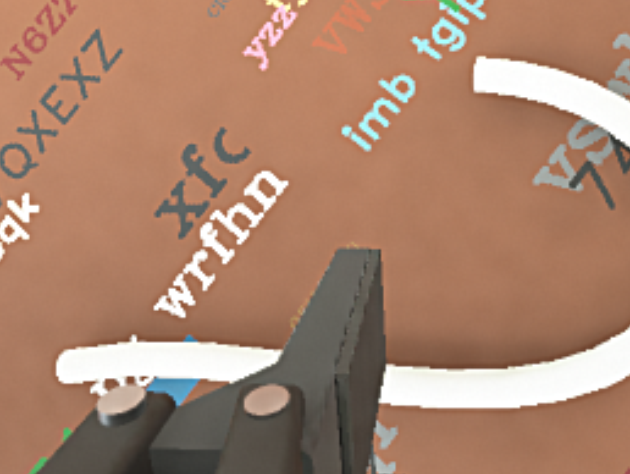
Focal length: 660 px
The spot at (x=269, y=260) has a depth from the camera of 147 millimetres.
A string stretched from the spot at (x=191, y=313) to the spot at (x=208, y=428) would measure 80 millimetres.
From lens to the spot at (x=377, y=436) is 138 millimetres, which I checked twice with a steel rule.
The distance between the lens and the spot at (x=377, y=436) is 138 millimetres.
